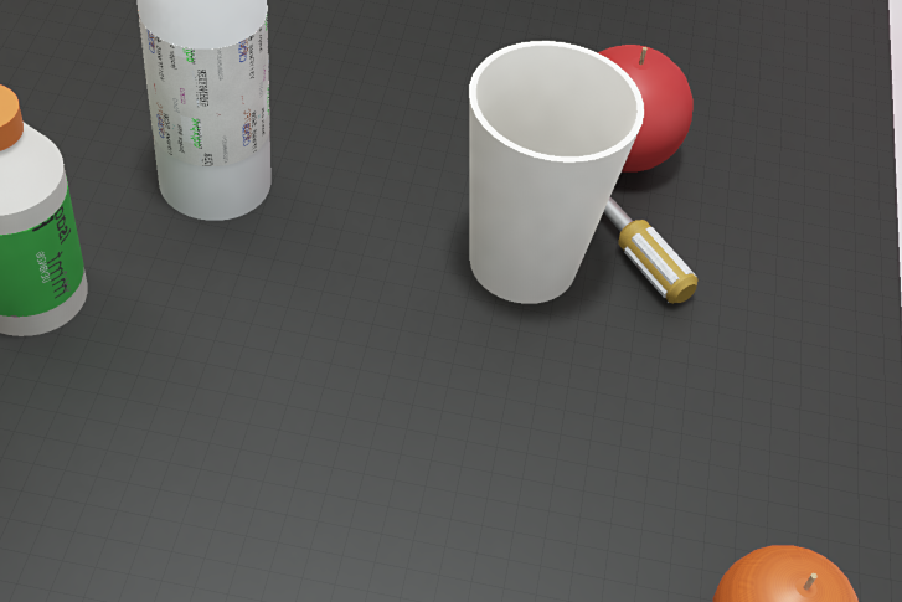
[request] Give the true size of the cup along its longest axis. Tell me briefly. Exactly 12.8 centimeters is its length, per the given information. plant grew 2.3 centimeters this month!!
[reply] Using the given value, 12.8 centimeters.
